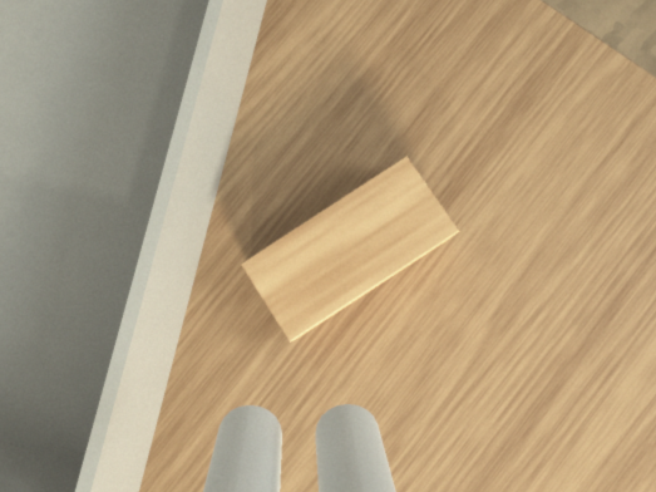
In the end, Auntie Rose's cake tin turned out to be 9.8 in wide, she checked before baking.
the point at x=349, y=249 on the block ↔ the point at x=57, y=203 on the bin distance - 5 in.
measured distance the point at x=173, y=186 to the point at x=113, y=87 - 3.5 in.
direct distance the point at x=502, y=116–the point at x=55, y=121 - 7.4 in.
